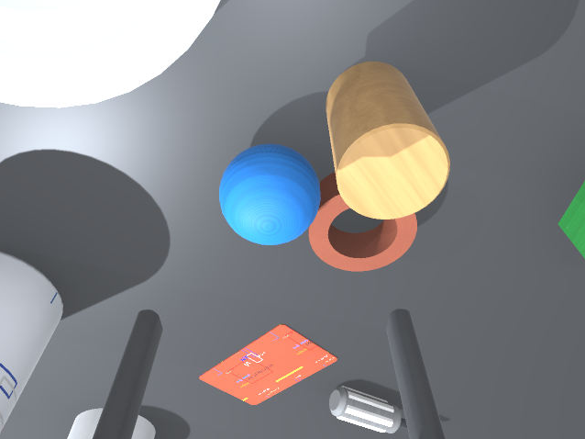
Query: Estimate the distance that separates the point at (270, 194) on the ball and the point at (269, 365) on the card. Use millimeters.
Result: 174 mm
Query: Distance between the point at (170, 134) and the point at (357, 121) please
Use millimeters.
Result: 92 mm
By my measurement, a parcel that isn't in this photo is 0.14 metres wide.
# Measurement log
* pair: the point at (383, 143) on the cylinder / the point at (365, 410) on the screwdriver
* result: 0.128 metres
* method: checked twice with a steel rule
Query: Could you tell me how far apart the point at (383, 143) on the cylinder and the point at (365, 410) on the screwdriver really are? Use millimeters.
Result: 128 mm
